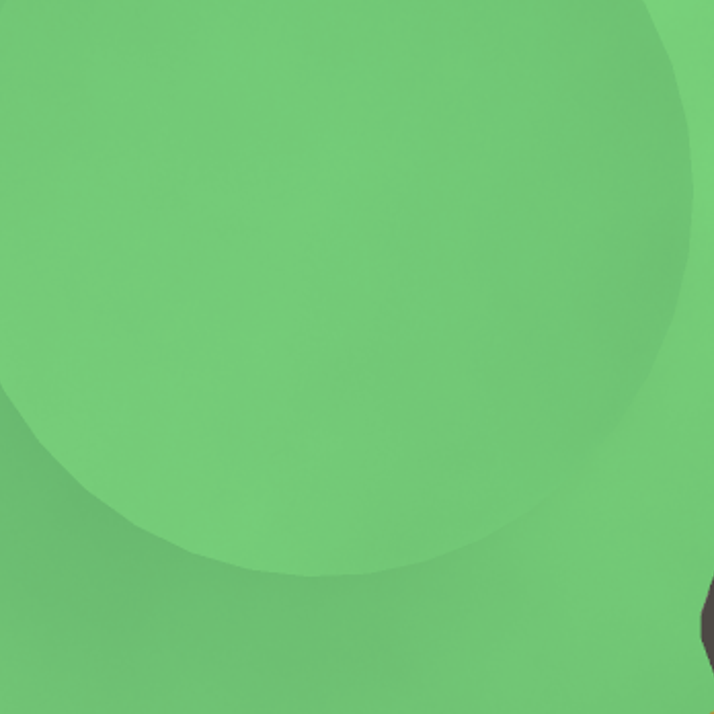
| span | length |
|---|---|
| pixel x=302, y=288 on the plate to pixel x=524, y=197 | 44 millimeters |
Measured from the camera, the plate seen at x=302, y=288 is 167 millimeters away.
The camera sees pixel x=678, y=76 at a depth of 172 millimeters.
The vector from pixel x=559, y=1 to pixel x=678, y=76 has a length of 26 millimeters.
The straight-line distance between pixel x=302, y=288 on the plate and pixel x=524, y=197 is 44 millimeters.
